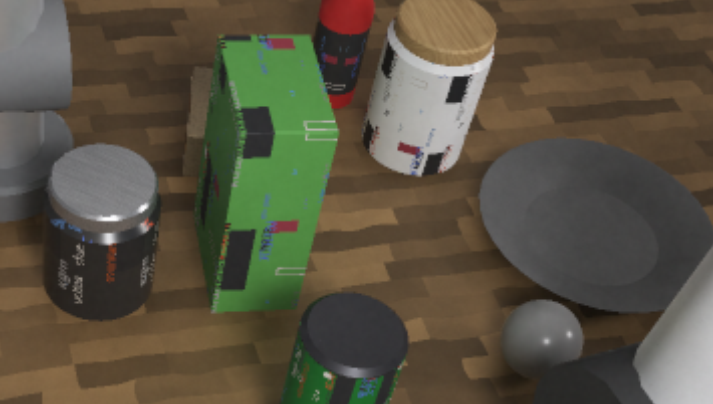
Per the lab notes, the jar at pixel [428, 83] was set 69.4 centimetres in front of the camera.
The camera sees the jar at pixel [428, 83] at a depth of 69.4 centimetres.
